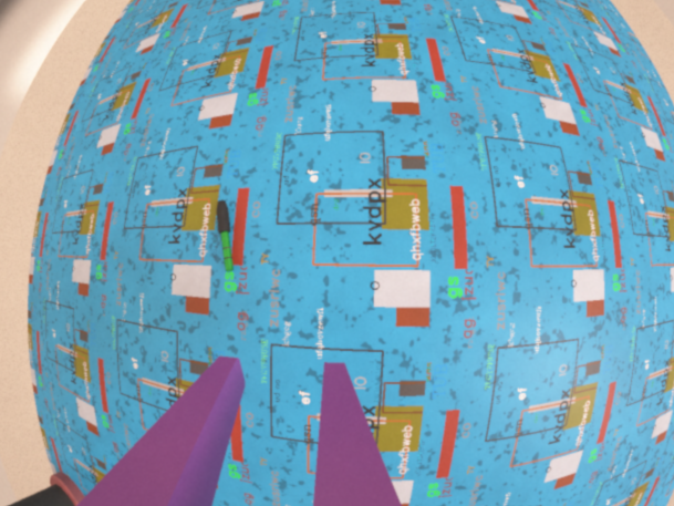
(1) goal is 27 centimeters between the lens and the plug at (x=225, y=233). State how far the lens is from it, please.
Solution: The z-distance from the camera to the plug at (x=225, y=233) is 20.4 centimeters.
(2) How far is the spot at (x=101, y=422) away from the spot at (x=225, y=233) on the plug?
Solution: The spot at (x=225, y=233) on the plug and the spot at (x=101, y=422) are 25.9 centimeters apart.
